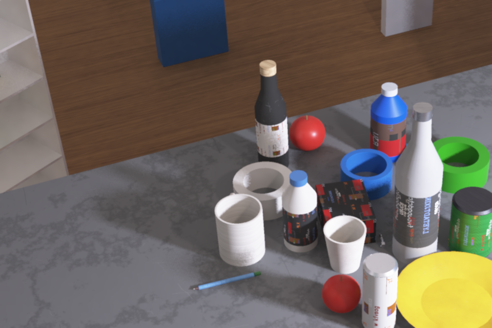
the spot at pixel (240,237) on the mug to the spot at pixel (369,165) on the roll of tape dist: 0.35 metres
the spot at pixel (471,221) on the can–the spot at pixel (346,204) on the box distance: 0.22 metres
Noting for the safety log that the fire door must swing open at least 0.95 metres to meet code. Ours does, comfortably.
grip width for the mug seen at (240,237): 0.08 metres
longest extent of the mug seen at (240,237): 0.13 metres
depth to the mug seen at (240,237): 1.57 metres
